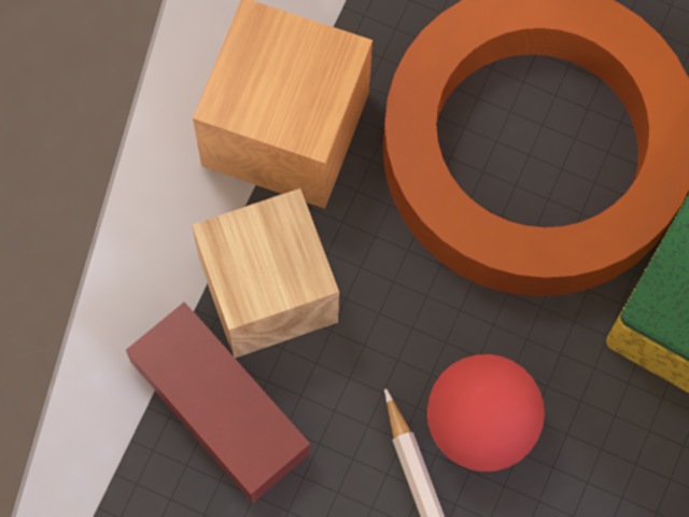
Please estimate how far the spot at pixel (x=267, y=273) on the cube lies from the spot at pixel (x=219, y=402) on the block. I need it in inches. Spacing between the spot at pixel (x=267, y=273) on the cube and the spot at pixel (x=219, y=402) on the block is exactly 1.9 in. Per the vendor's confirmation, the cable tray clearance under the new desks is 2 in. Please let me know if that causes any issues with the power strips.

1.9 in

